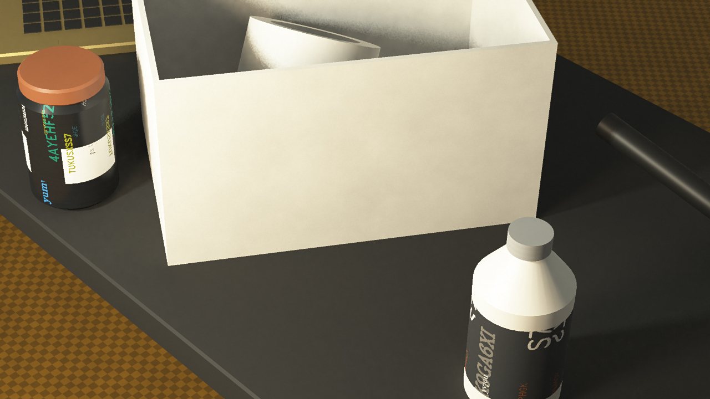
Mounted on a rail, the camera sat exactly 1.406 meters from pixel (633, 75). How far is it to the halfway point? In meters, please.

0.703 m

